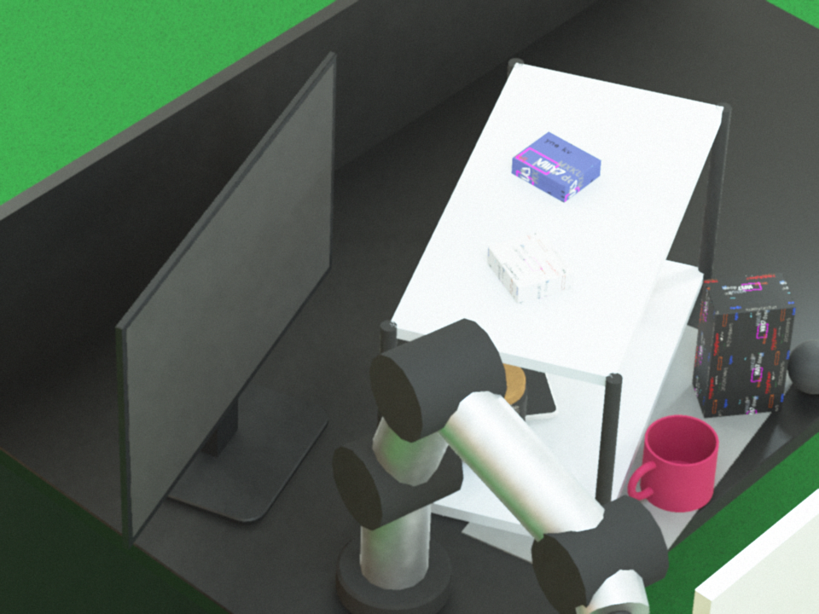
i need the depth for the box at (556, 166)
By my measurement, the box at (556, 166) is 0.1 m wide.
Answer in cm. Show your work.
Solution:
True size = 10.0 cm (from the question)
Endpoints: (524, 148), (588, 184)
Apparent size = sqrt((588 - 524)**2 + (184 - 148)**2) = 73 px
Focal length ~ 3530 px
Distance from the camera = focal length * true size / apparent size = 3530 * 10.0 / 73 = 483.6 cm
